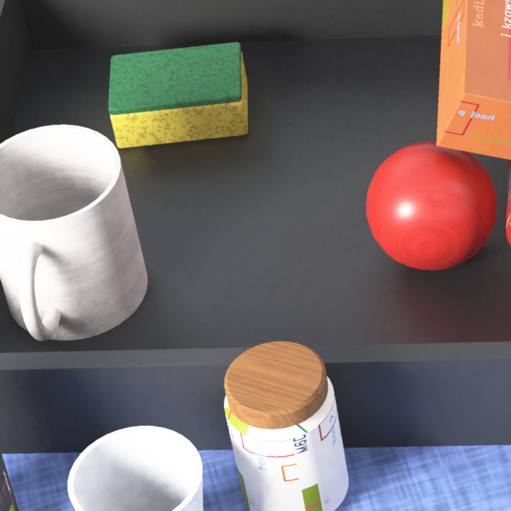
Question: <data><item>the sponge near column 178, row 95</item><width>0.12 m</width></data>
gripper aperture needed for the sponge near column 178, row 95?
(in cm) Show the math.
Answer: Physical size = 12.0 cm, as given
No estimate is needed, so the answer is 12.0 cm.
